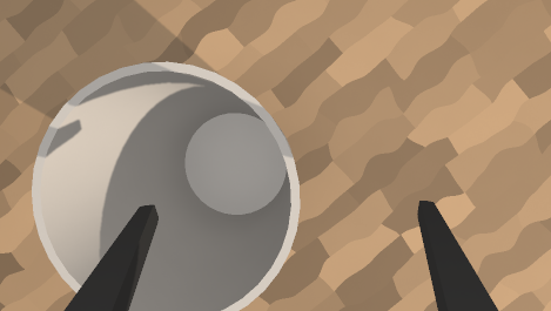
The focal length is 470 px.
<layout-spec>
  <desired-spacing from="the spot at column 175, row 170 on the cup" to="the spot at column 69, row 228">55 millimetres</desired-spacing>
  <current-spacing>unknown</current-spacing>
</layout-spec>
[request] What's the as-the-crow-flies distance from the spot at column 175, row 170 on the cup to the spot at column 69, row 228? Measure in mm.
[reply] It's about 87 mm.
